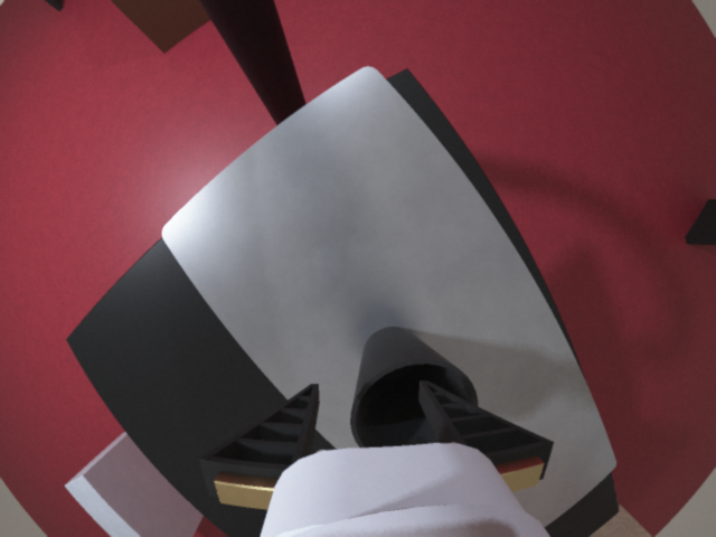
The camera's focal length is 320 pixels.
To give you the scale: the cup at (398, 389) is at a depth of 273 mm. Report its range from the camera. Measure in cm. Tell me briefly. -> Measured from the camera, the cup at (398, 389) is 27.3 cm away.
